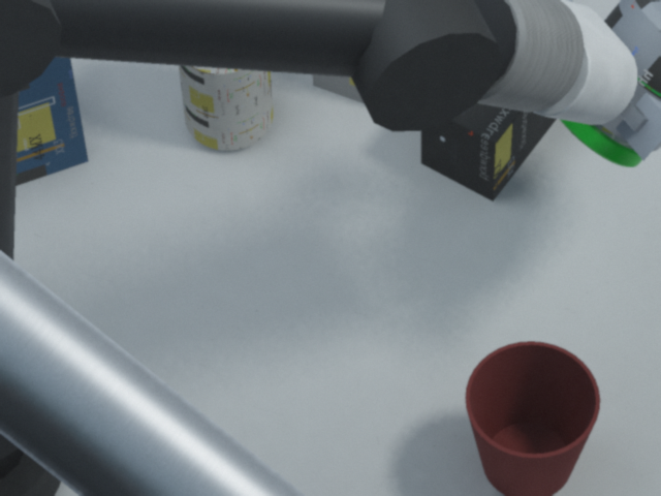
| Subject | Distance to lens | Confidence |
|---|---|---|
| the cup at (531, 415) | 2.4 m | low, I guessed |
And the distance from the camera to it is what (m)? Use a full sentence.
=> Relative to the camera, the cup at (531, 415) sits at a depth of 1.8 m.
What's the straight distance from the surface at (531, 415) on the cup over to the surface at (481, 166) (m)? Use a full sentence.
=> In the real scene, the surface at (531, 415) on the cup and the surface at (481, 166) are separated by 0.2 m, point to point.
